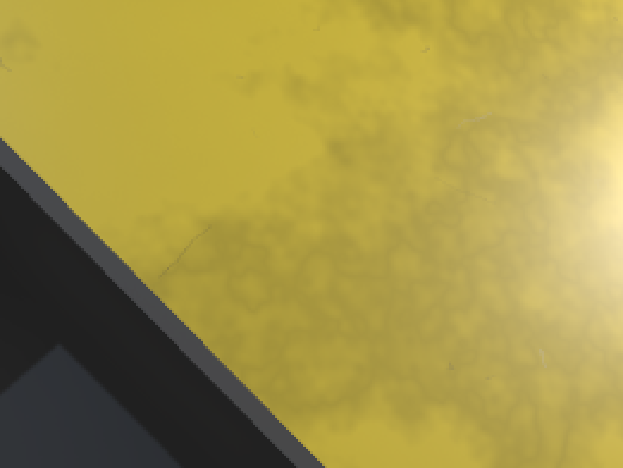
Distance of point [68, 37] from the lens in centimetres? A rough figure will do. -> approx. 32 cm
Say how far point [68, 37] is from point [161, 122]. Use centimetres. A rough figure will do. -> approx. 4 cm
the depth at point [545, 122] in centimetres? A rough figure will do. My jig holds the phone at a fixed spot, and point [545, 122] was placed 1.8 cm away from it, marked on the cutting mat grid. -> It looks closer to 35 cm, so I'd double-check that 1.8 cm.
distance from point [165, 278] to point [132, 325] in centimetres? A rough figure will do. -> approx. 7 cm
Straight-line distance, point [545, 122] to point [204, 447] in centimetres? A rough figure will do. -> approx. 17 cm
